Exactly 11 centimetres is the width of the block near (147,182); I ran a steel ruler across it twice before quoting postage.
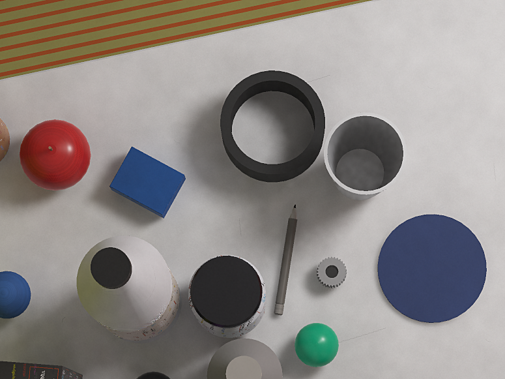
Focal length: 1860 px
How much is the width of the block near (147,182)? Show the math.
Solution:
Actual size = 11.0 cm (as stated)
So the width is 11.0 cm.
